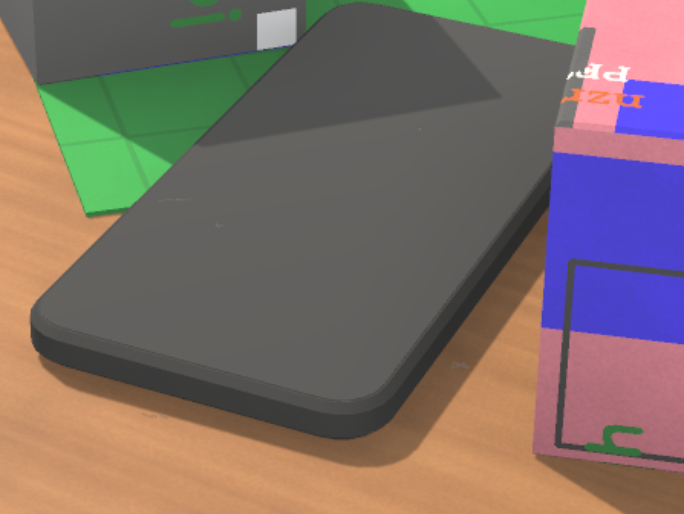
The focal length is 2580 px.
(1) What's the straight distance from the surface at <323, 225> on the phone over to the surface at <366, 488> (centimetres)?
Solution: The straight-line distance between the surface at <323, 225> on the phone and the surface at <366, 488> is 7.2 centimeters.
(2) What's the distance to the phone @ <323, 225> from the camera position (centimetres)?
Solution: Along the camera's viewing axis, the phone @ <323, 225> is 49.8 centimeters out.
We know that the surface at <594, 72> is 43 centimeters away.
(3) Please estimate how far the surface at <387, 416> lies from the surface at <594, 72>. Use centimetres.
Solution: The direct distance between the surface at <387, 416> and the surface at <594, 72> works out to 7.2 centimeters.
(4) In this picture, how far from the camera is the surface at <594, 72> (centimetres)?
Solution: The distance between the lens and the surface at <594, 72> is 43 centimeters.
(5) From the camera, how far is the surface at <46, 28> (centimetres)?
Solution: Relative to the camera, the surface at <46, 28> sits at a depth of 55.3 centimeters.
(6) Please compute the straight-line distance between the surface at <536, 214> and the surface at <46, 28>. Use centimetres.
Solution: The distance from the surface at <536, 214> to the surface at <46, 28> is 11.8 centimeters.
